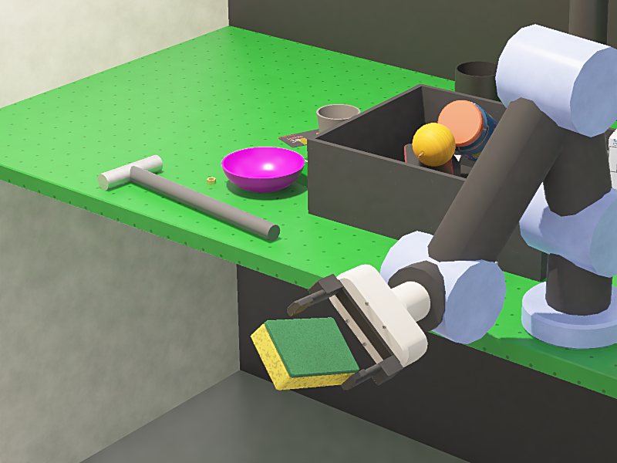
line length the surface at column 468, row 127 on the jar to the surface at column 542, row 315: 0.46 meters
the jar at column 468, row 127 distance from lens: 2.53 meters
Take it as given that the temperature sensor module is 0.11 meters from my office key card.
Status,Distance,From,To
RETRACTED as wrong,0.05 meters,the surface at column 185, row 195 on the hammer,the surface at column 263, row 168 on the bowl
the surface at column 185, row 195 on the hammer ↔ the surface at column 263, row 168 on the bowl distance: 0.17 meters
